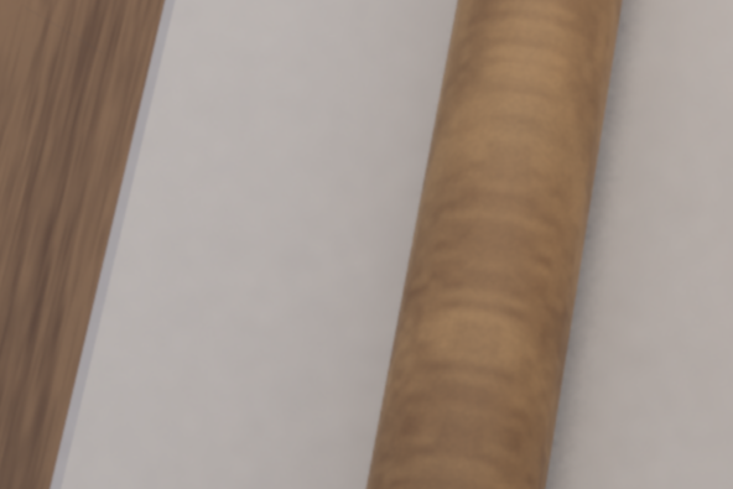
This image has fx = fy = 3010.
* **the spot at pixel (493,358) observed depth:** 42.1 centimeters.
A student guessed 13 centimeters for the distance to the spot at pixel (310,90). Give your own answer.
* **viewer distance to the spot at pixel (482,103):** 44.1 centimeters.
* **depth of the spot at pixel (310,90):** 47.1 centimeters.
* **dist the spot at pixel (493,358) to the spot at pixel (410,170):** 5.2 centimeters.
